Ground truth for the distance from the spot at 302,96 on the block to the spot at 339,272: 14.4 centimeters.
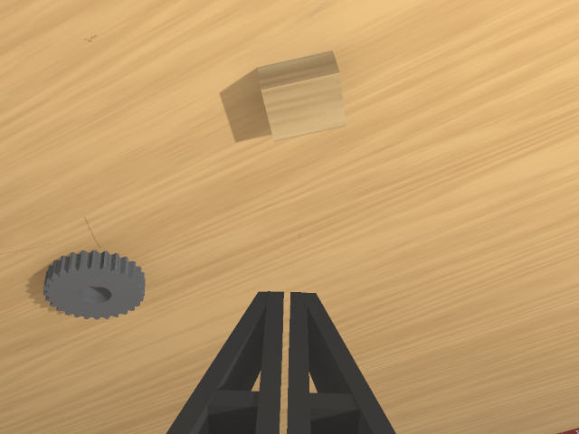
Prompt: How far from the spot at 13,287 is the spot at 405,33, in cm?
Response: 23.4

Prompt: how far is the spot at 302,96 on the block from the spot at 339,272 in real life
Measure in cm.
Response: 14.4

